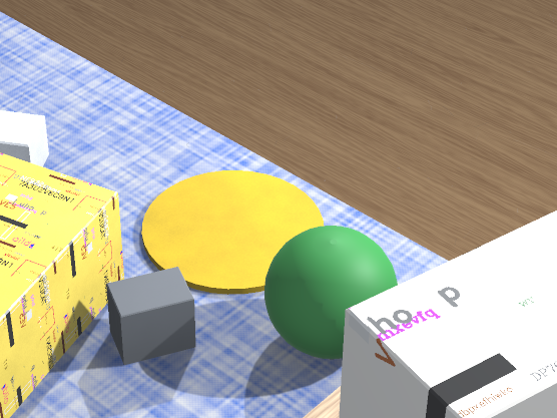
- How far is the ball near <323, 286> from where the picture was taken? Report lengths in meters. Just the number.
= 0.722
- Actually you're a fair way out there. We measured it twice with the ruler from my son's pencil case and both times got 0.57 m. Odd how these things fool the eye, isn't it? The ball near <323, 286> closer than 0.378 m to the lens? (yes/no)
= No
